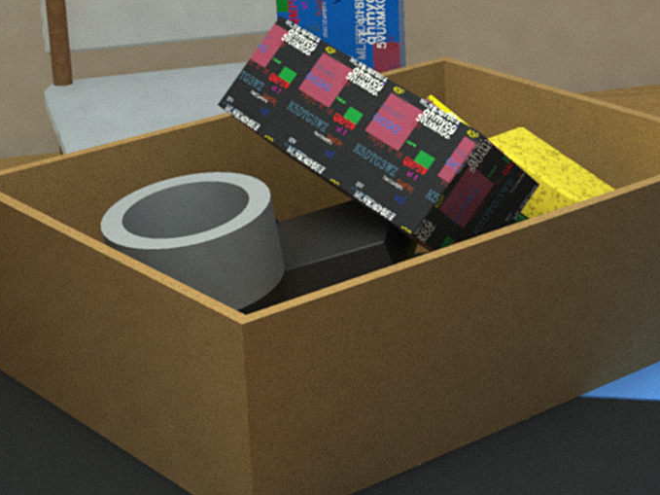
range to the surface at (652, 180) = 108 cm.
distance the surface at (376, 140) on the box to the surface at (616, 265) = 16 cm.
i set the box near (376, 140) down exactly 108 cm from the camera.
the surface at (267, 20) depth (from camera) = 265 cm.
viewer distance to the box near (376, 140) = 108 cm.
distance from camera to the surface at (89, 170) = 117 cm.
